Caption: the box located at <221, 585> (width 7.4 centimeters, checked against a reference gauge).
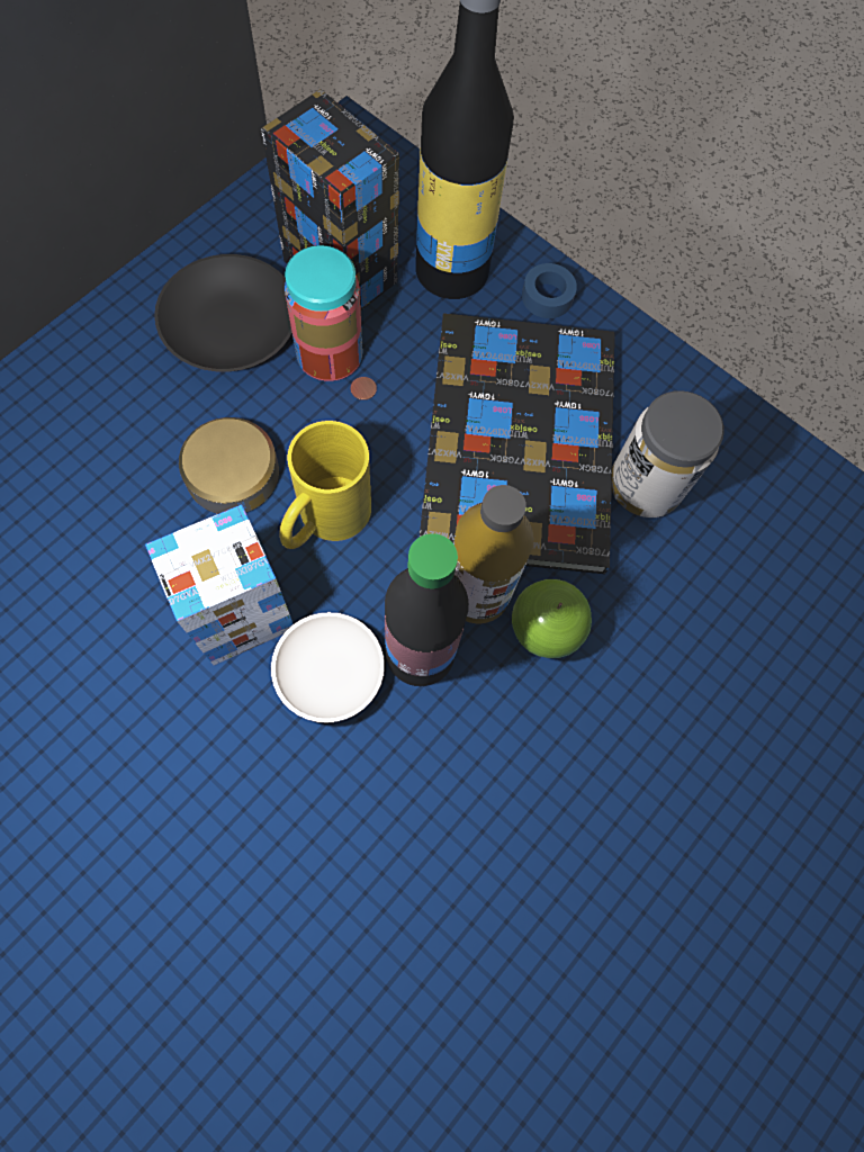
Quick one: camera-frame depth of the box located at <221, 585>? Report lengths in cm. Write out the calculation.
True span ≈ 7.4 cm (your figure)
Opposite edges: (172, 607), (270, 567)
Span in the image = √((270 - 172)² + (607 - 567)²) = 106 px
Focal length ≈ 840 px
Depth = focal length · true span / span in the image = 840 · 7.4 / 106 = 58.6 cm
